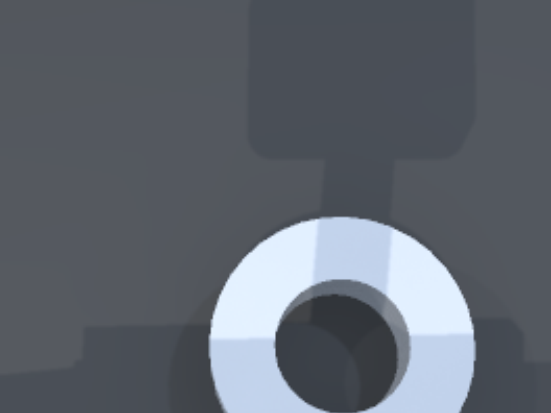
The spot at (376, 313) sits 27.4 cm from the camera.
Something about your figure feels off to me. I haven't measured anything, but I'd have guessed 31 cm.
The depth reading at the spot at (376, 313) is 27.4 cm.
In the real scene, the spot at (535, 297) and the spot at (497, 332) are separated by 1.4 cm, point to point.
